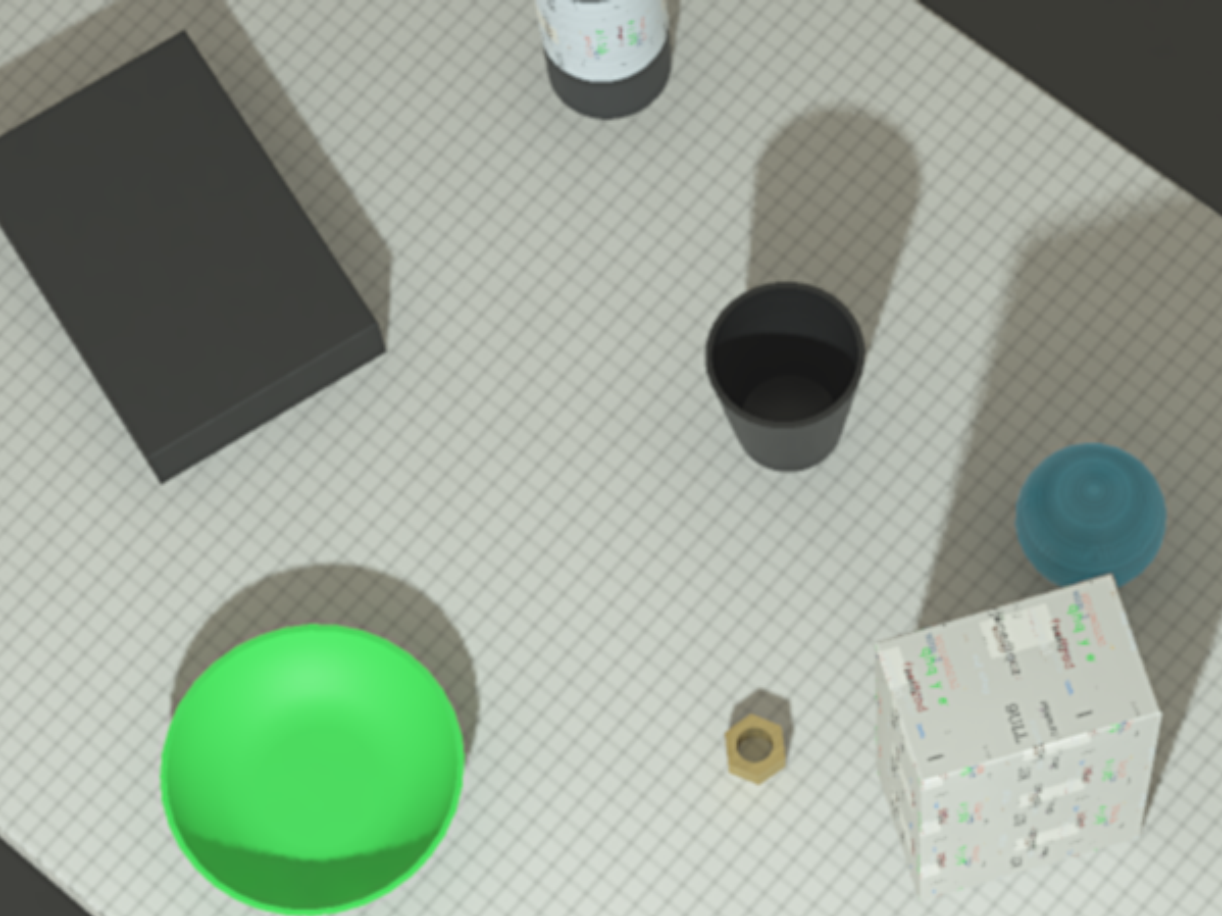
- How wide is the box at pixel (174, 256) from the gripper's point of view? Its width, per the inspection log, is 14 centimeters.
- 14 centimeters
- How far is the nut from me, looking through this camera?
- around 210 centimeters
